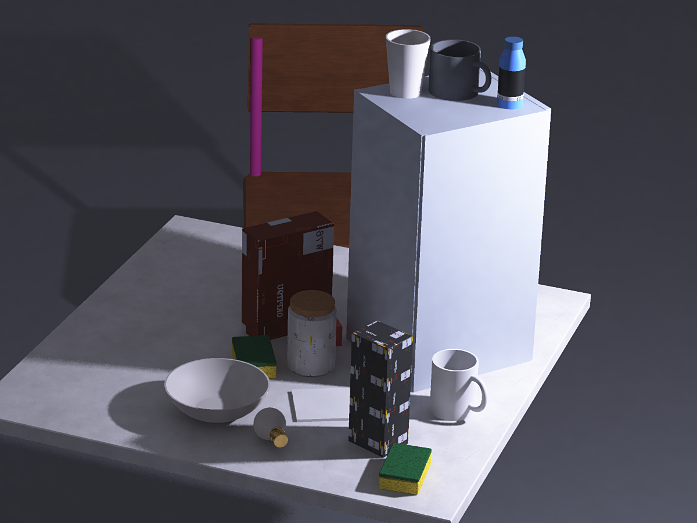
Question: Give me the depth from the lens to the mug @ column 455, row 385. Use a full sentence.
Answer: The z-distance from the camera to the mug @ column 455, row 385 is 379 cm.

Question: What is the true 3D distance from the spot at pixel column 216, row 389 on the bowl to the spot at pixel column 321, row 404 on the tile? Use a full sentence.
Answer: Going straight from the spot at pixel column 216, row 389 on the bowl to the spot at pixel column 321, row 404 on the tile covers 18 cm.

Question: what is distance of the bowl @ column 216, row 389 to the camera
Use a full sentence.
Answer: The z-distance from the camera to the bowl @ column 216, row 389 is 388 cm.

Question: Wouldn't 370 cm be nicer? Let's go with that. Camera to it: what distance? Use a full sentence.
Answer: The bowl @ column 216, row 389 has a depth from the camera of 388 cm.

